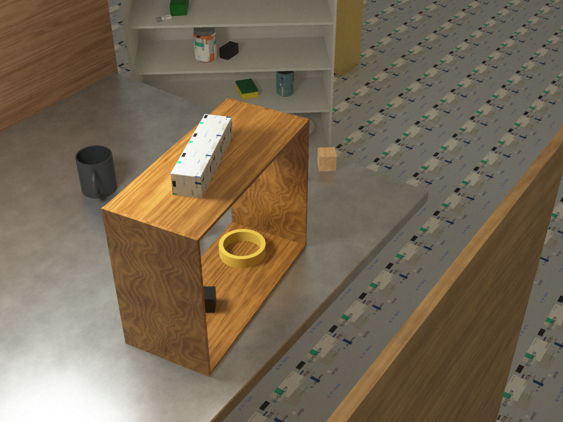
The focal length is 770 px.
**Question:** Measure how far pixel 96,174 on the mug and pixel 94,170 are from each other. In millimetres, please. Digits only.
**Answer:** 15

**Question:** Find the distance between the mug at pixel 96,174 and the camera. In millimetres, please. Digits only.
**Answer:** 1682

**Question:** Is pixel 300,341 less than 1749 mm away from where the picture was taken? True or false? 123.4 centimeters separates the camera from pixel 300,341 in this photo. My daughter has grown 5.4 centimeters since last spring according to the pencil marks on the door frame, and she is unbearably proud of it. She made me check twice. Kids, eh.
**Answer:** true

